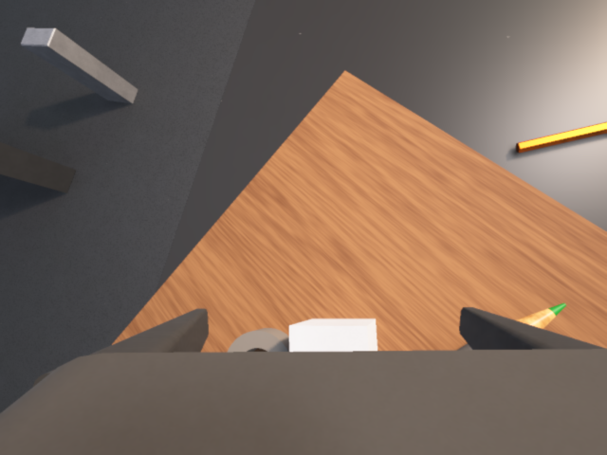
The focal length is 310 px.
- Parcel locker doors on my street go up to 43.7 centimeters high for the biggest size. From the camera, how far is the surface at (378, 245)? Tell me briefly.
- Depth: 23 centimeters.
